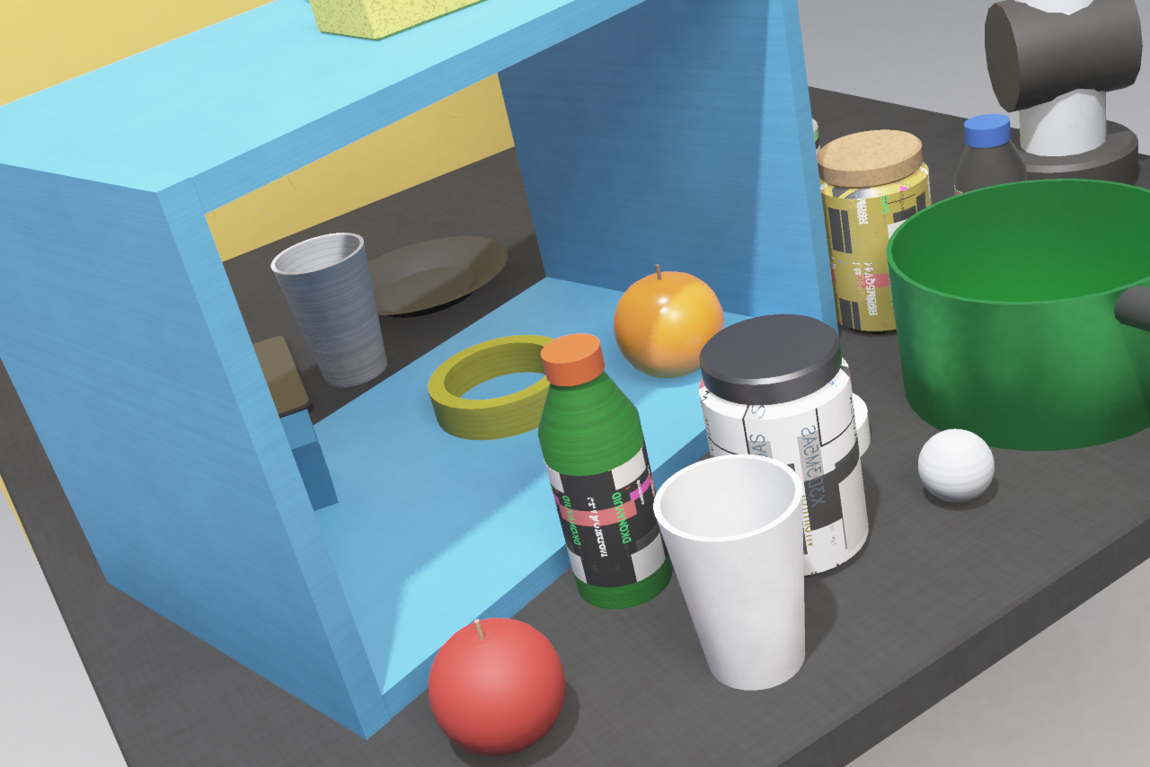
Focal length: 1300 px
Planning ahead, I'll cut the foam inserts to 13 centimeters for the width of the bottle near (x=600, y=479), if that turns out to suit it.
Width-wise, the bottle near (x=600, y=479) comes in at 5 centimeters.
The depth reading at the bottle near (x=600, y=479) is 65 centimeters.
